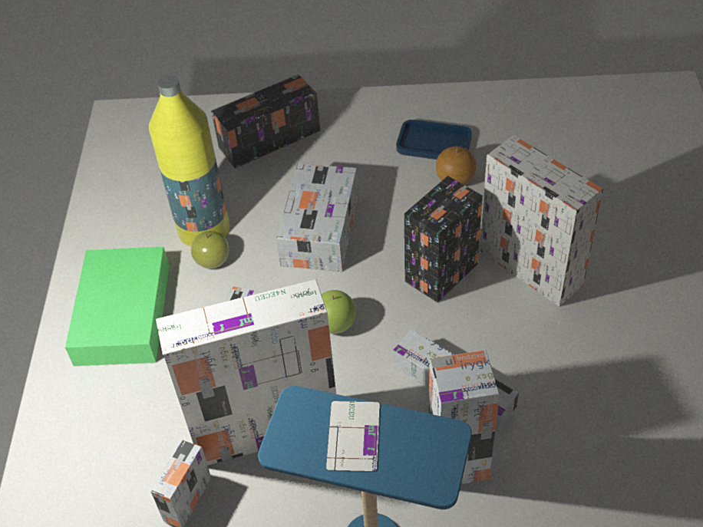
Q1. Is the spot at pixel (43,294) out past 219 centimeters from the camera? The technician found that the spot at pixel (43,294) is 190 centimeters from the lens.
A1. No

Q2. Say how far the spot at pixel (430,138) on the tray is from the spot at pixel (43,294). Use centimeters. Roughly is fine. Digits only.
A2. 97

